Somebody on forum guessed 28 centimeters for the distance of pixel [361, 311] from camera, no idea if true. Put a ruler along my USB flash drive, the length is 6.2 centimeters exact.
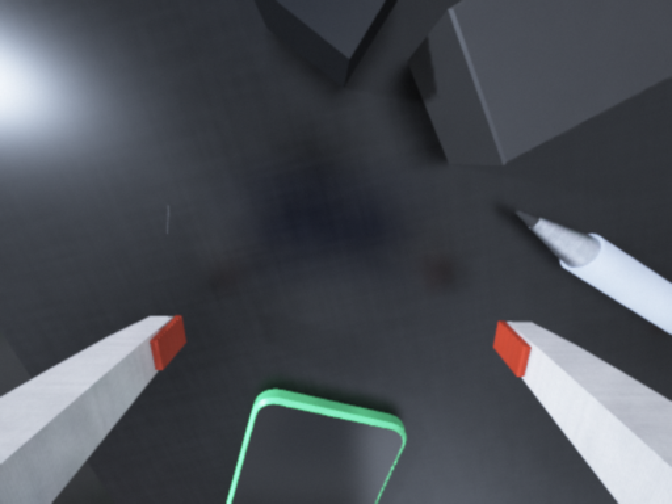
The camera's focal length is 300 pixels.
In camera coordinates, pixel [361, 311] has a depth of 13 centimeters.
